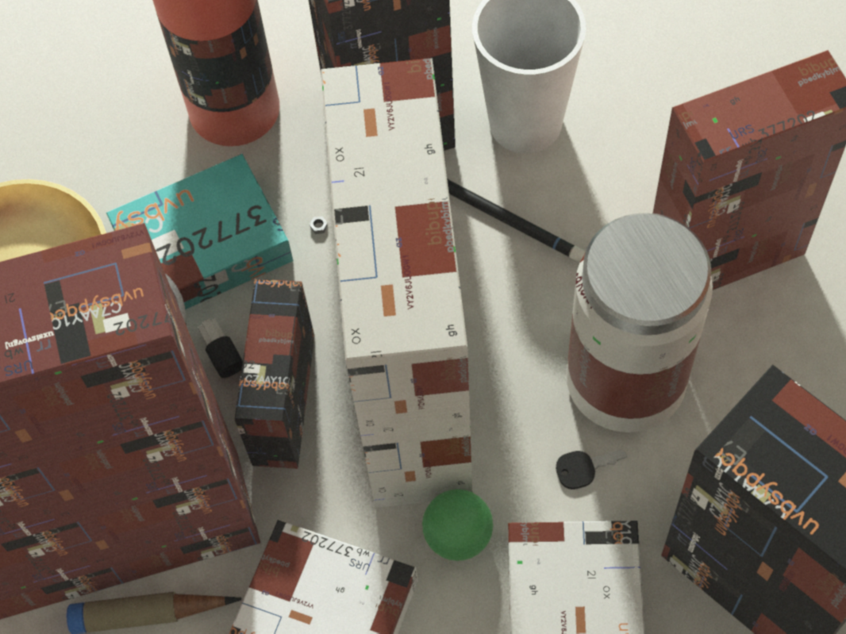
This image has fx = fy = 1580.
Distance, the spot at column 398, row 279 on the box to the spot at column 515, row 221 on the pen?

10 in

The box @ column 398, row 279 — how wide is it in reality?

2.2 in

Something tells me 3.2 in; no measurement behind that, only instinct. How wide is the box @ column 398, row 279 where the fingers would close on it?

2.2 in

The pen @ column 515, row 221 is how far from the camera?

38.8 in

